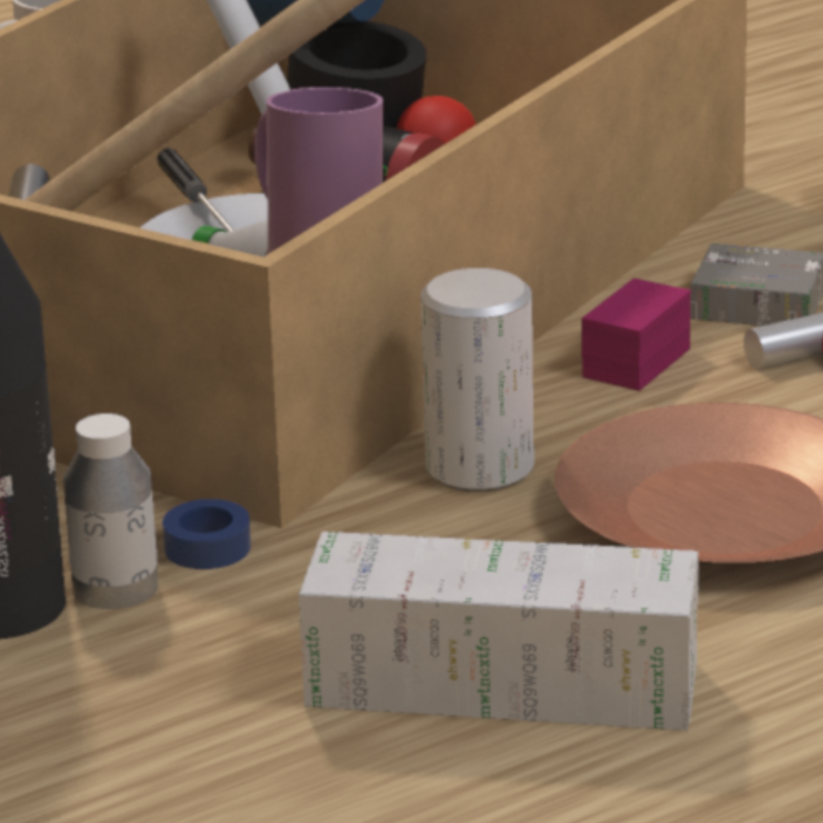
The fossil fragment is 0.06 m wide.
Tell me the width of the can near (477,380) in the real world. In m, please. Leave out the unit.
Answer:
0.07
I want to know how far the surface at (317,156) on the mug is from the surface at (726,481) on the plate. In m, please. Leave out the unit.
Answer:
0.32
